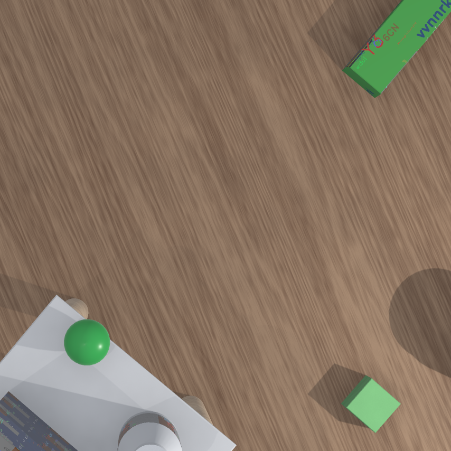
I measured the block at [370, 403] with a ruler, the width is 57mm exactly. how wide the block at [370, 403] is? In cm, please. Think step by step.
Real size = 5.7 cm, as given
No estimate is needed, so the answer is 5.7 cm.
